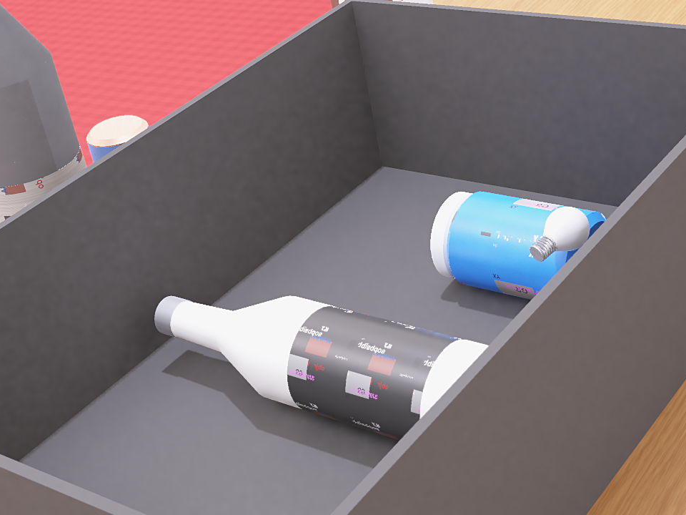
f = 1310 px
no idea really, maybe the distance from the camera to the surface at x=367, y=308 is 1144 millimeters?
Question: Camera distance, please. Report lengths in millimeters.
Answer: ~1040 millimeters

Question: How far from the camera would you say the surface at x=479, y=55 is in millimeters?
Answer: ~1111 millimeters

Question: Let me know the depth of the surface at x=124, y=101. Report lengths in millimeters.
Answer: ~3909 millimeters

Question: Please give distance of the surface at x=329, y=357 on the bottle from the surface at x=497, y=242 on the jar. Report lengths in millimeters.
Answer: ~178 millimeters

